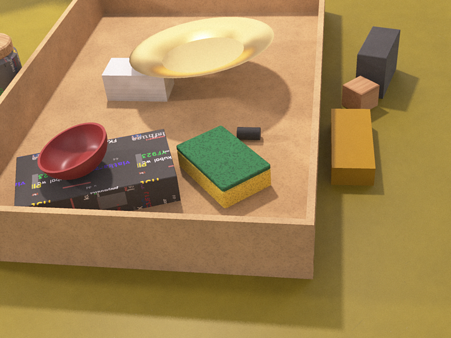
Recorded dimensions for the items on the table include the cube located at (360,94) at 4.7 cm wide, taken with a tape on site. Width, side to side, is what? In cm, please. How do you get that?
Actual size ≈ 4.7 cm, as given
Answer: 4.7 cm
